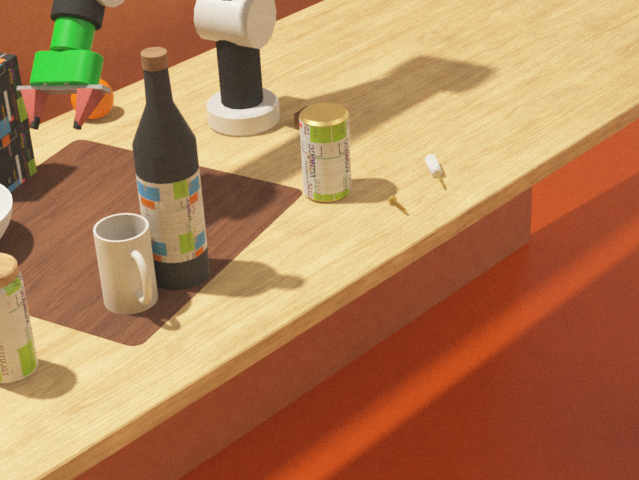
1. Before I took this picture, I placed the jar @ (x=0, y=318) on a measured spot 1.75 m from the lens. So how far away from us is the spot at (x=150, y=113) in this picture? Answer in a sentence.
The depth is 1.86 m.
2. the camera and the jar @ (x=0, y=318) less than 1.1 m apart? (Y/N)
N
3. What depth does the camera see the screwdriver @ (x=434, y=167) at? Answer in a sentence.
It's 2.22 m away.
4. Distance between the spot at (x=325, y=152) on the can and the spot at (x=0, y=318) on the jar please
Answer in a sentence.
It comes to 0.61 m.
